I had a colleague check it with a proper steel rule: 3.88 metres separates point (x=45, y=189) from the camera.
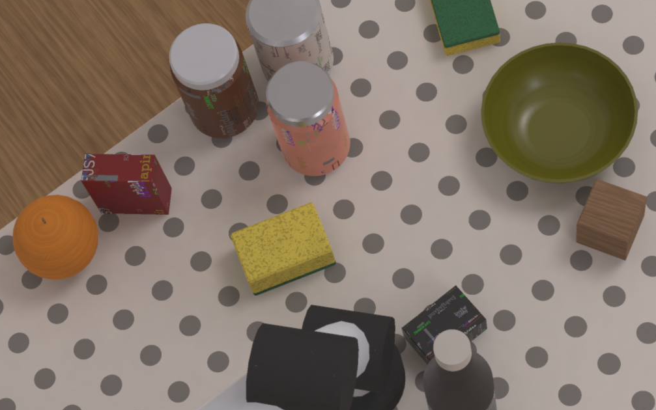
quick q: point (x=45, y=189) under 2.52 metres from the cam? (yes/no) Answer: no
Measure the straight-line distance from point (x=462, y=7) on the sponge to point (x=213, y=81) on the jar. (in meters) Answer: approx. 0.39 metres
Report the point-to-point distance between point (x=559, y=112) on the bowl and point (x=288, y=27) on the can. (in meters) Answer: approx. 0.39 metres
